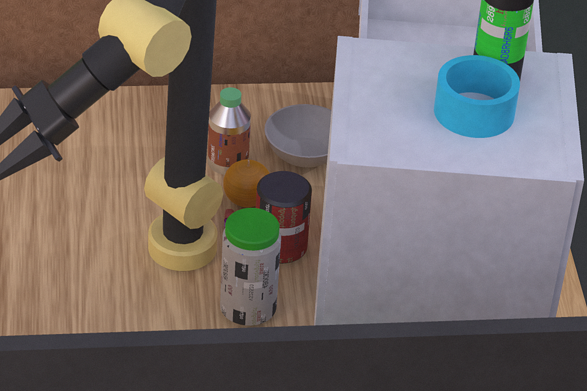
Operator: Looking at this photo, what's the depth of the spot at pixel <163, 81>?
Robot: The depth is 2.85 m.
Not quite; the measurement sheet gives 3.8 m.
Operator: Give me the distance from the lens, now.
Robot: 3.8 m, as you mentioned.
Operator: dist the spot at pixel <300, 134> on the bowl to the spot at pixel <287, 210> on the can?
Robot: It comes to 0.39 m.
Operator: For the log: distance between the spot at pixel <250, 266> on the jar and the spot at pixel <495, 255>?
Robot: It comes to 0.47 m.
